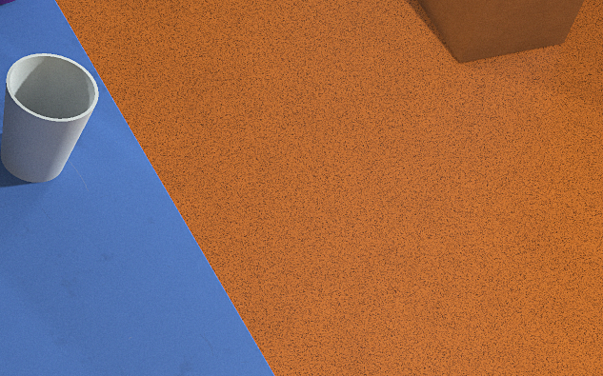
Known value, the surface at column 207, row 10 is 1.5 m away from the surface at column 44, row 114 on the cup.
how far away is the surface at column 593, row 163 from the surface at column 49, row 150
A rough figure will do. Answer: 1.7 m
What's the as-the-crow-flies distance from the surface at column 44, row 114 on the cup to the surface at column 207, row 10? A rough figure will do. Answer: 1.5 m
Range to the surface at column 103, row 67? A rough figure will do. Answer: 4 m
